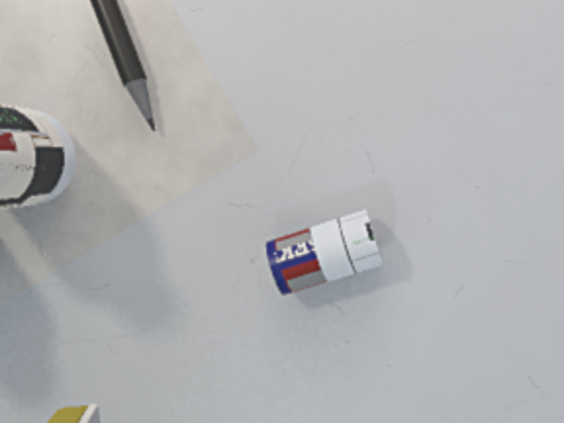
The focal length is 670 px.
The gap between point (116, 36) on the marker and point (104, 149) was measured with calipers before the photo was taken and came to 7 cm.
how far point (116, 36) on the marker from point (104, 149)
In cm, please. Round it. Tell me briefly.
It comes to 7 cm.
